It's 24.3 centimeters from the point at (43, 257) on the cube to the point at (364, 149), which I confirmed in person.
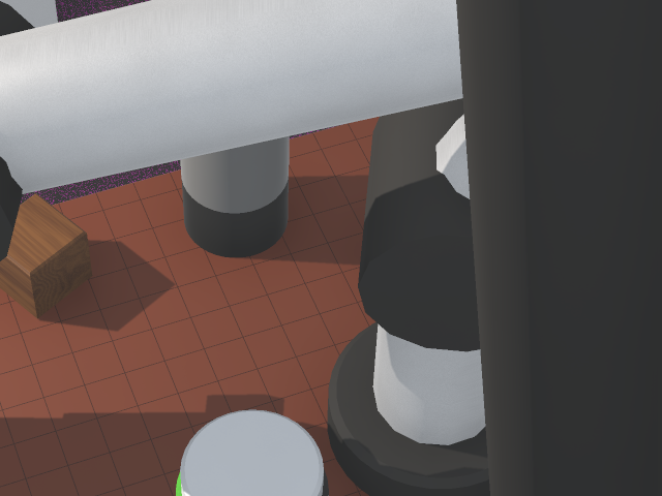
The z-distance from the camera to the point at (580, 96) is 46.8 centimeters.
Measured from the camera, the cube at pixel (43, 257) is 110.2 centimeters away.
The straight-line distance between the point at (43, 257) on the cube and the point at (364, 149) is 24.3 centimeters.
